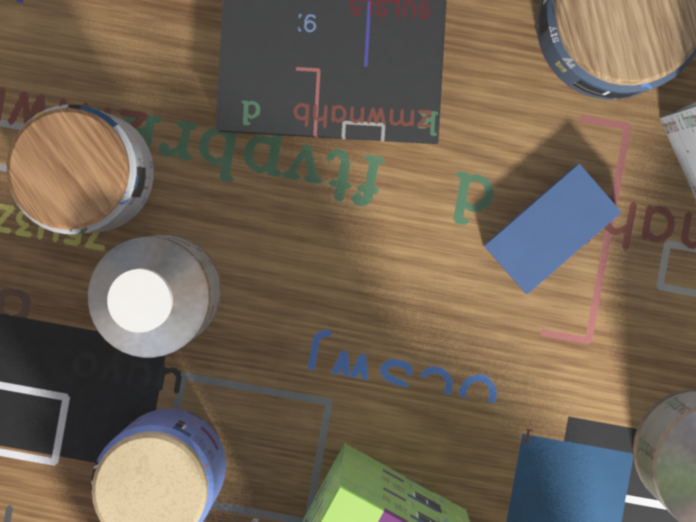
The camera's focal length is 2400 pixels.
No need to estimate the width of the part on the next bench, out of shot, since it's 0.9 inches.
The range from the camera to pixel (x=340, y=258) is 50.9 inches.
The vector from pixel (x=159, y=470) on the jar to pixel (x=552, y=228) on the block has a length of 9.9 inches.
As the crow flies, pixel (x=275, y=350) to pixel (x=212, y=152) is 4.4 inches.
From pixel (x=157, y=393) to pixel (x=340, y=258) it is 4.8 inches.
